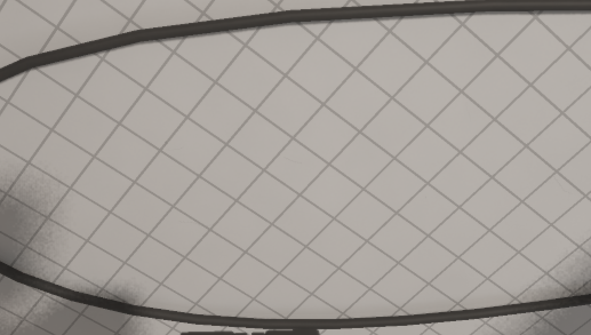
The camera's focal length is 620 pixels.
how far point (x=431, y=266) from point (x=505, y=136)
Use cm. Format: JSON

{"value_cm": 5.9}

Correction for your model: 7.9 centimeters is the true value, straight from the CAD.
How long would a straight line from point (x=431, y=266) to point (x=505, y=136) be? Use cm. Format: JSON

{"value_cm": 7.9}

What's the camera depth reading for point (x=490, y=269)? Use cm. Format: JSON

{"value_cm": 31.8}

